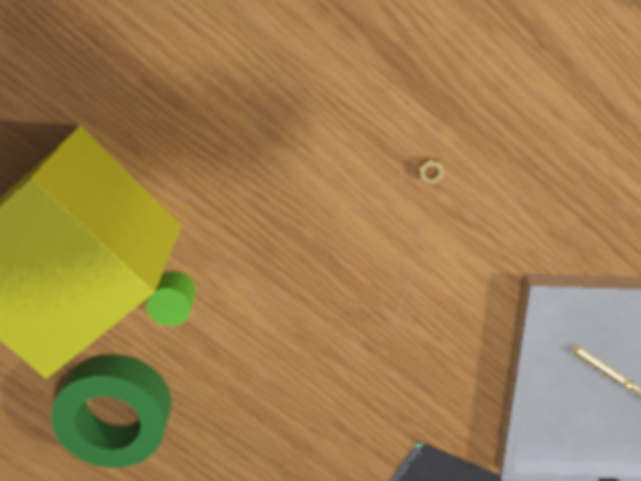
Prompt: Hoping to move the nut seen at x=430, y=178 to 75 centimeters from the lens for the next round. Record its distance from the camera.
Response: Close to 34.7 centimeters.

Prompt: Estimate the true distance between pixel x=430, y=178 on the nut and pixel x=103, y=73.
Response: Straight line: 14.7 centimeters.

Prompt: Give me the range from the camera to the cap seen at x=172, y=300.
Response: Looks like 36.1 centimeters.

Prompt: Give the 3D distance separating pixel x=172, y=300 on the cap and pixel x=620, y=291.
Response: Estimated: 20.3 centimeters.

